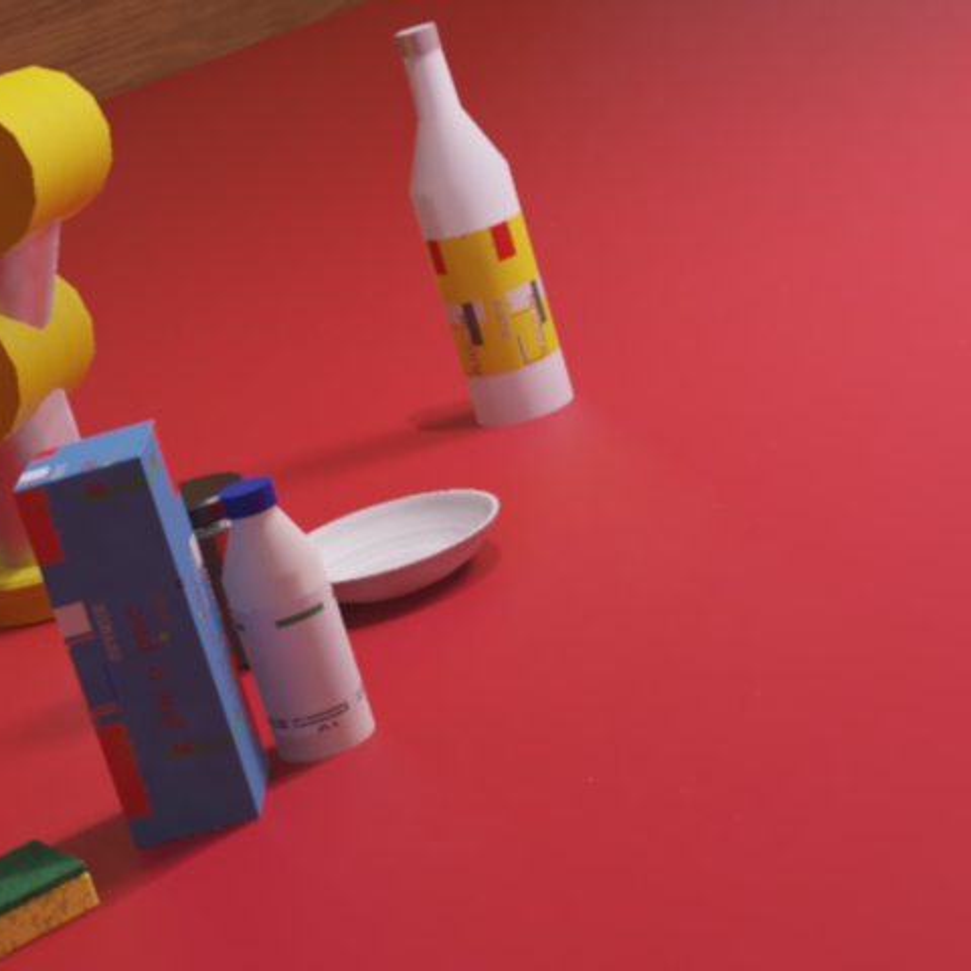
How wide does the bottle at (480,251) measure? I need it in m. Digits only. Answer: 0.07
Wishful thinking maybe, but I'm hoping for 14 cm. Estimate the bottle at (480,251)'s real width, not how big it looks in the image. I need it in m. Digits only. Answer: 0.07
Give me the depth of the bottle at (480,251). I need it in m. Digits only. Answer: 1.92
